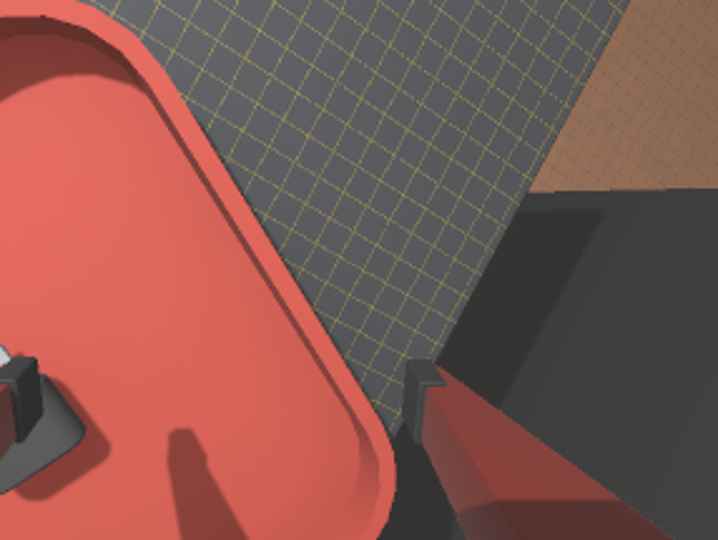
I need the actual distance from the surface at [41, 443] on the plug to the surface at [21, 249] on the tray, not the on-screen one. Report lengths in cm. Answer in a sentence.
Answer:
The direct distance between the surface at [41, 443] on the plug and the surface at [21, 249] on the tray works out to 7.2 cm.
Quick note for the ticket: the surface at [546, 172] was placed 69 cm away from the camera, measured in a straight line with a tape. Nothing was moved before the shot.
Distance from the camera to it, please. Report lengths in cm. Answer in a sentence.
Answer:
The surface at [546, 172] has a depth from the camera of 69 cm.
